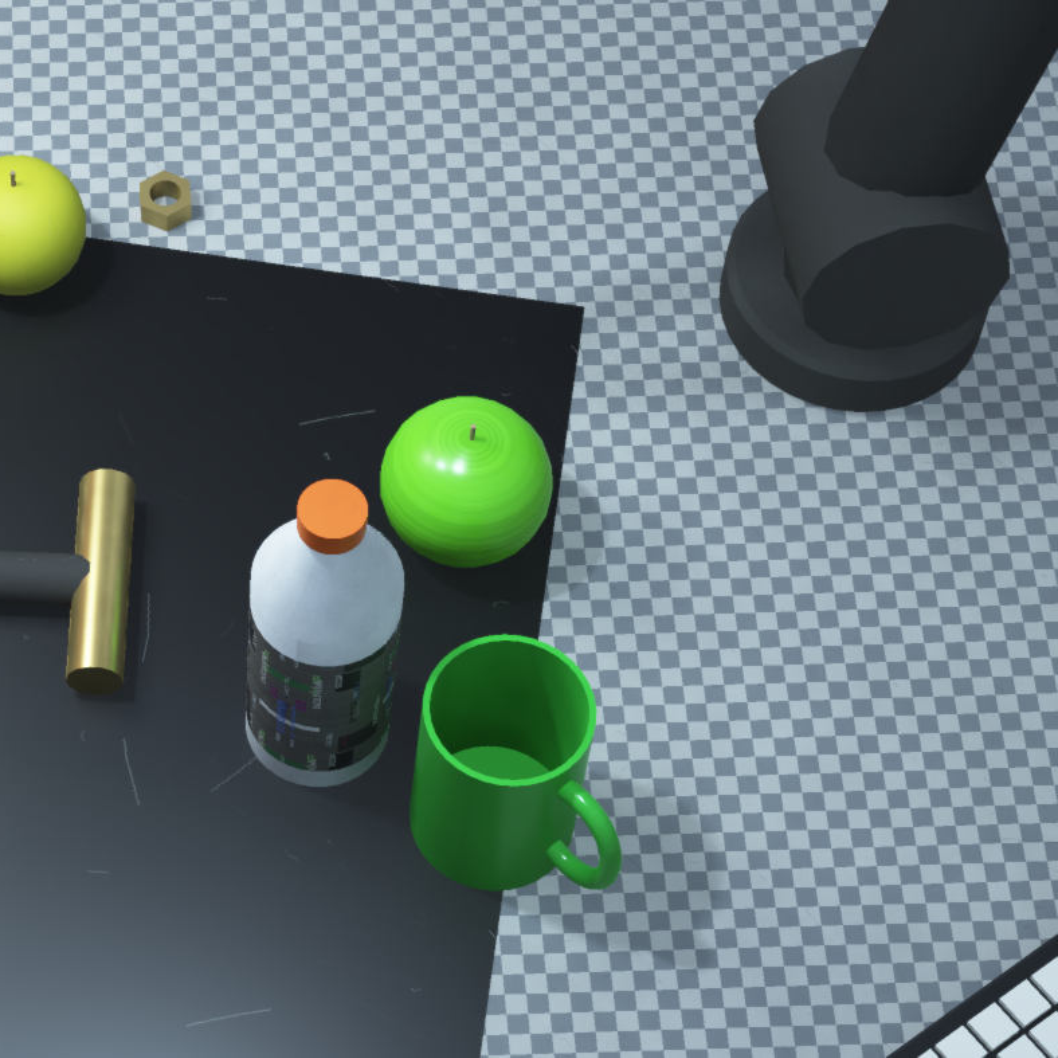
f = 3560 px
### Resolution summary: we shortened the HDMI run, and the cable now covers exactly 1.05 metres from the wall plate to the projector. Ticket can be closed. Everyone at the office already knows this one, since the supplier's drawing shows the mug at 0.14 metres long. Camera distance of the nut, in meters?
approx. 2.15 metres

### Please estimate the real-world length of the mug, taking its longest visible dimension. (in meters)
0.14 metres

